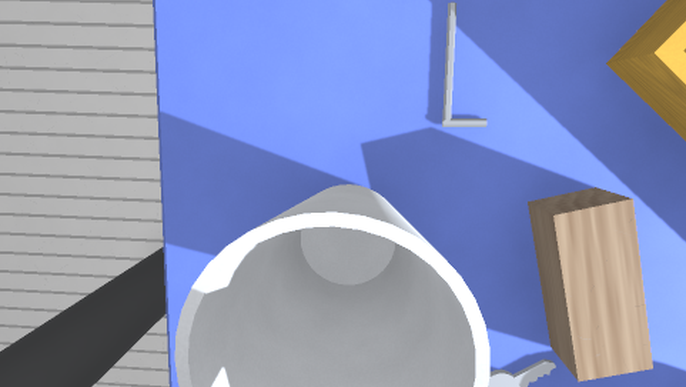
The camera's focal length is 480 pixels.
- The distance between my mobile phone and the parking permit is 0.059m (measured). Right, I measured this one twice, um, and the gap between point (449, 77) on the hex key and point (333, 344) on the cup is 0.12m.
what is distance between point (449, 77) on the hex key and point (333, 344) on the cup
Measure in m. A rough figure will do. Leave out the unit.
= 0.12
